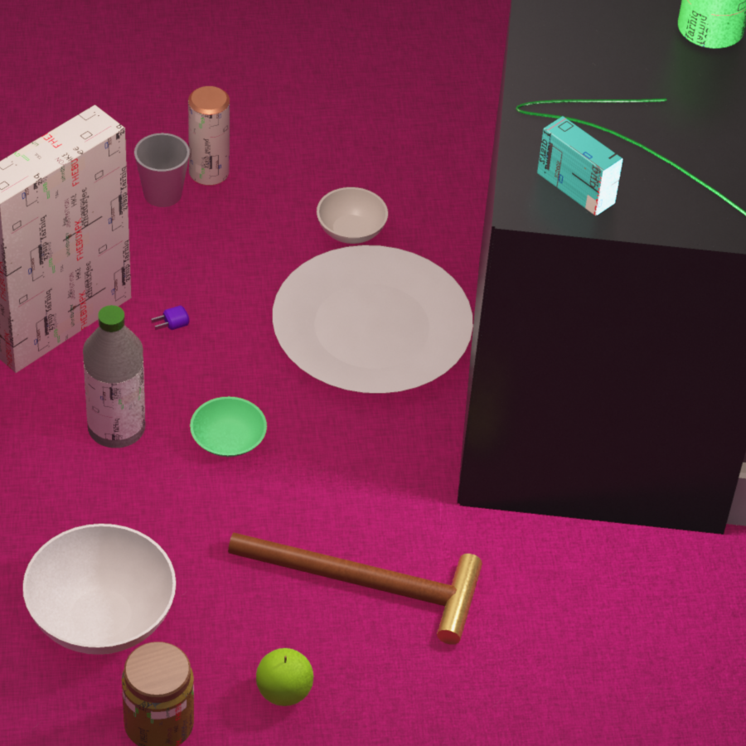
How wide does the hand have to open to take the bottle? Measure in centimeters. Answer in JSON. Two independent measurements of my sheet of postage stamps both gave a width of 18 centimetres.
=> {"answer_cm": 7}
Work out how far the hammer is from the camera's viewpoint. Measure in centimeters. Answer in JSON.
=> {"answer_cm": 268}
